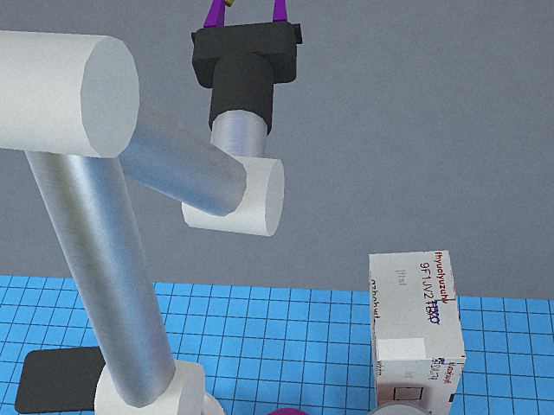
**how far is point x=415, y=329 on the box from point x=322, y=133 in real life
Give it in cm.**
about 139cm

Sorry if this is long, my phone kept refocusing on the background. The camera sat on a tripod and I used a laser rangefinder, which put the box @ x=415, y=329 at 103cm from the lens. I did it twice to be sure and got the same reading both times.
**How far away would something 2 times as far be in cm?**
206cm

